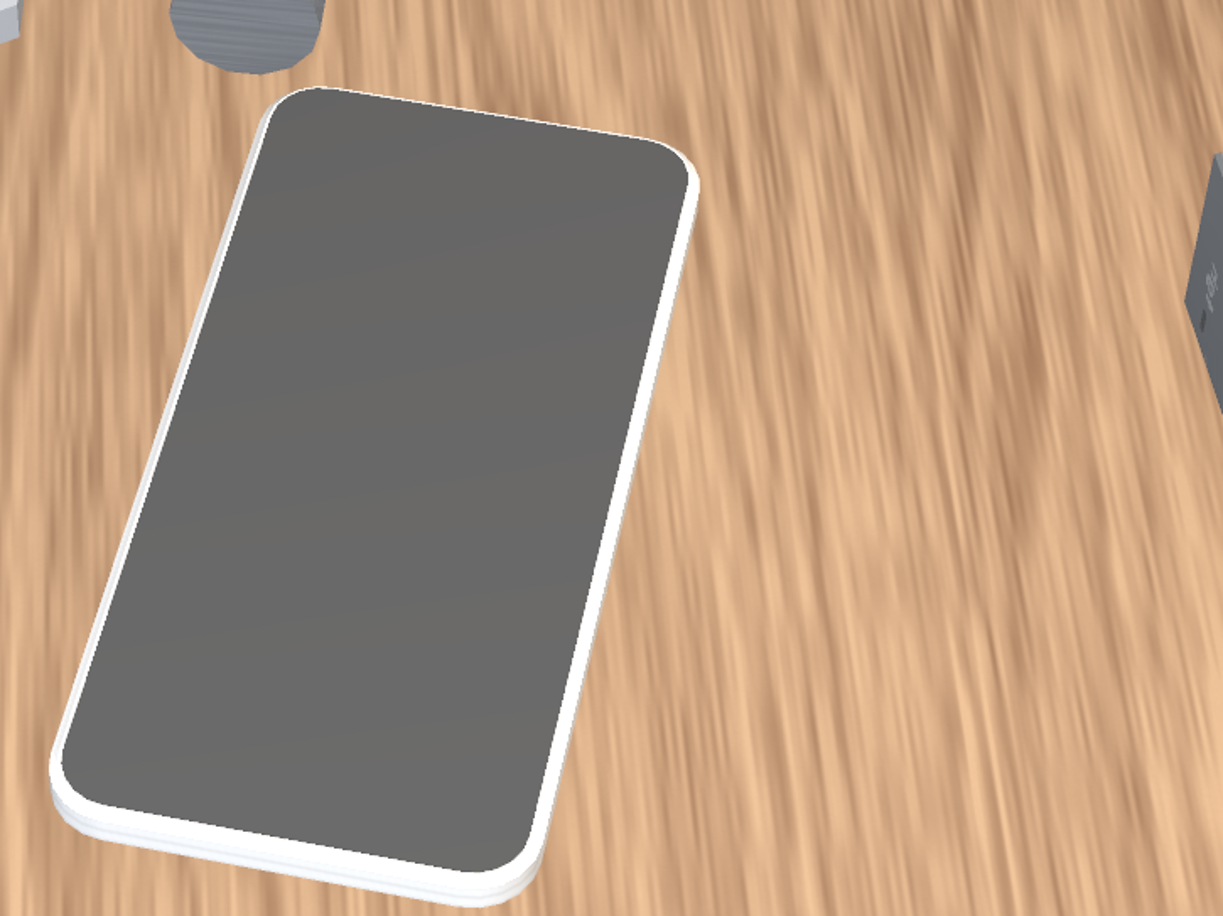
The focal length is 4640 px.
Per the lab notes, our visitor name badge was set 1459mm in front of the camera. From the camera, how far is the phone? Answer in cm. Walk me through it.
Actual span ≈ 7.8 cm
Edge pixels: (156, 436), (617, 547)
Span in the image = sqrt((617 - 156)^2 + (547 - 436)^2) = 474 px
Distance from the camera = focal length * actual span / span in the image = 4640 * 7.8 / 474 = 76.4 cm
